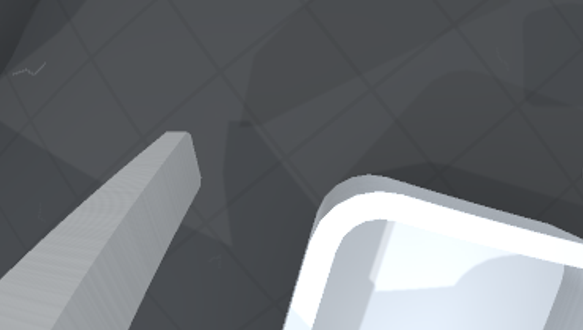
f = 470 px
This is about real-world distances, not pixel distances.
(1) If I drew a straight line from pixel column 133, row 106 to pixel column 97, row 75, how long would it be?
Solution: 1.7 centimeters.
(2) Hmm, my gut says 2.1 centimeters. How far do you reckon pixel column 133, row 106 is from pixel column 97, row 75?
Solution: 1.7 centimeters.
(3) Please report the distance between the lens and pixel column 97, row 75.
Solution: 14.2 centimeters.
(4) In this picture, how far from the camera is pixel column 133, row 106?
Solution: 14.1 centimeters.
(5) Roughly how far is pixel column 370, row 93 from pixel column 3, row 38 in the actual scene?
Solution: 12.4 centimeters.
